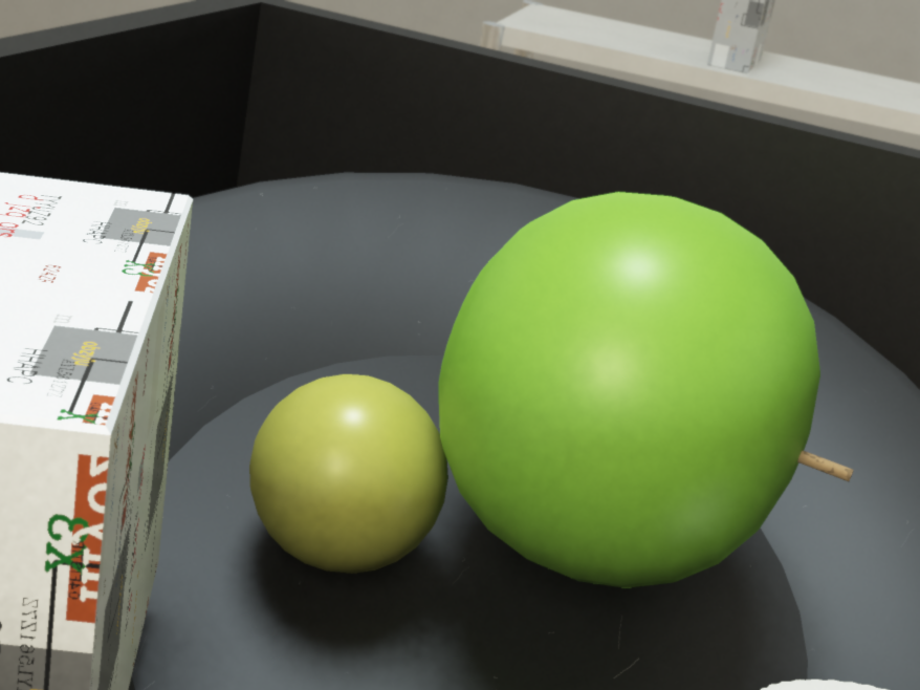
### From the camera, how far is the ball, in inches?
13.4 inches

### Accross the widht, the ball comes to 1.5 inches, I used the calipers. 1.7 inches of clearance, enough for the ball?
Yes

